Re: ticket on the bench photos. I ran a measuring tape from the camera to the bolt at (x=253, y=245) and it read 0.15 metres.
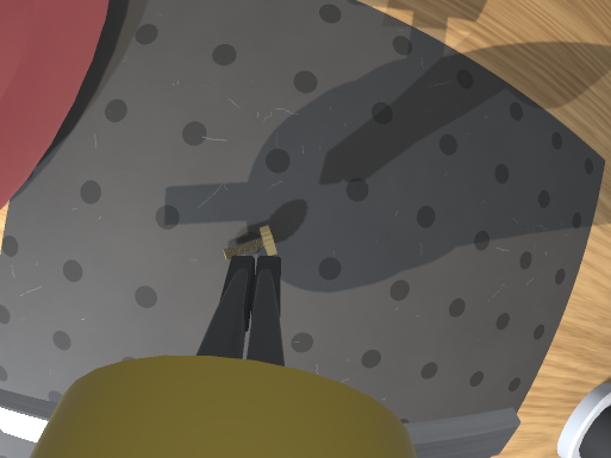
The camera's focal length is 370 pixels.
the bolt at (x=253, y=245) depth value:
0.15 metres.
